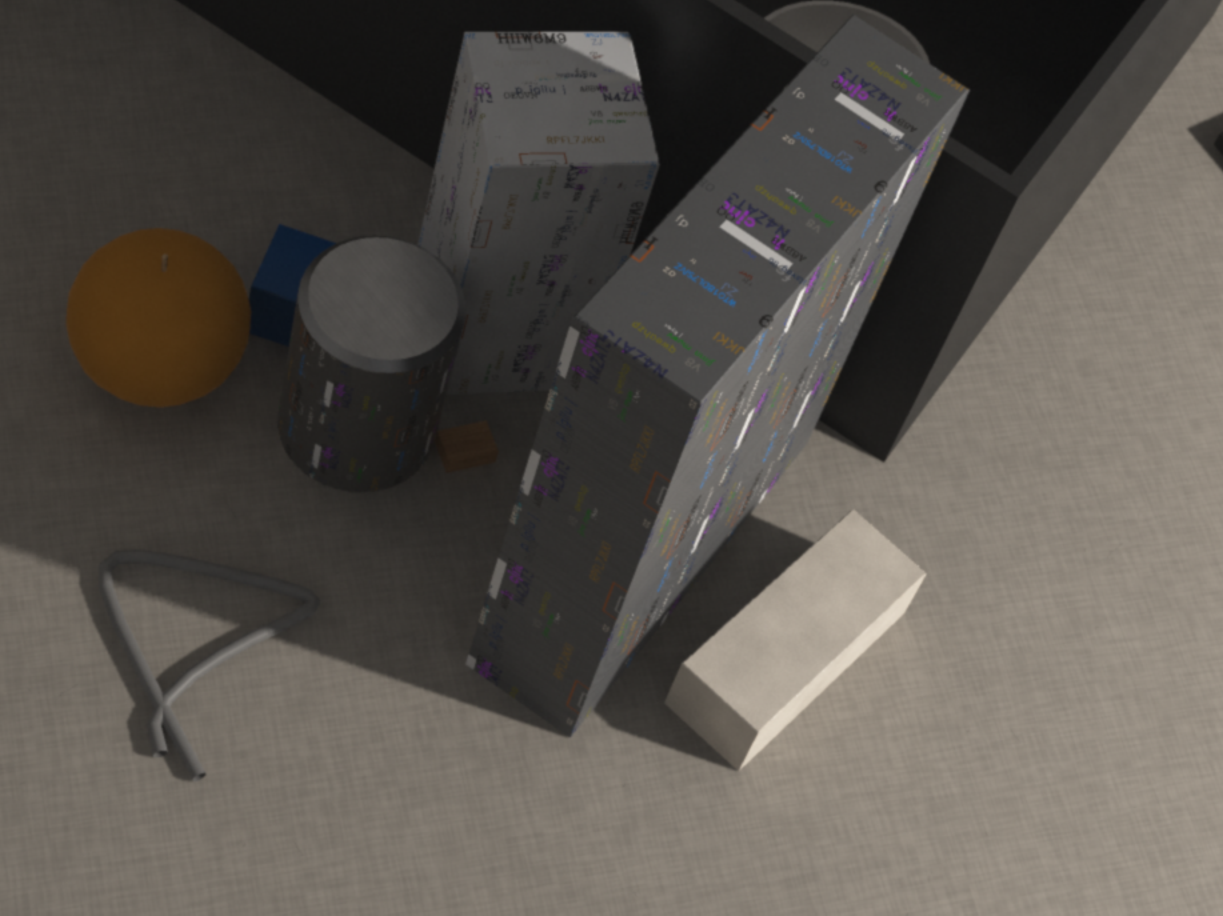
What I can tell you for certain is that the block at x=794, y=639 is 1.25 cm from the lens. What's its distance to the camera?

That 1.25 cm doesn't fit this picture. I'd estimate 1.25 m.

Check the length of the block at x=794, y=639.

~0.13 m

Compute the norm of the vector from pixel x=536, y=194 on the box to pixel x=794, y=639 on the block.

~0.23 m

